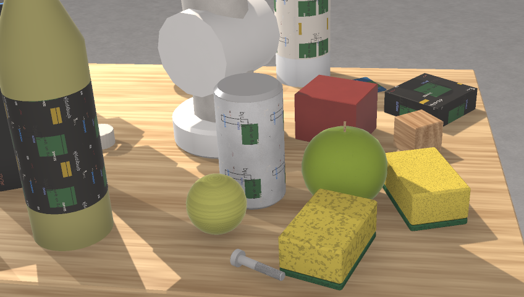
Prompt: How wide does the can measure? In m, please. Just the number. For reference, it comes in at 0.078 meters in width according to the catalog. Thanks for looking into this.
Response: 0.078

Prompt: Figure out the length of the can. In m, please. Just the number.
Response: 0.163

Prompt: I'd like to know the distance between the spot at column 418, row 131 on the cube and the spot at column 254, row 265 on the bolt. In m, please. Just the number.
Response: 0.326

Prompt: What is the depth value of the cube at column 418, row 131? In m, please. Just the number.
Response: 0.957

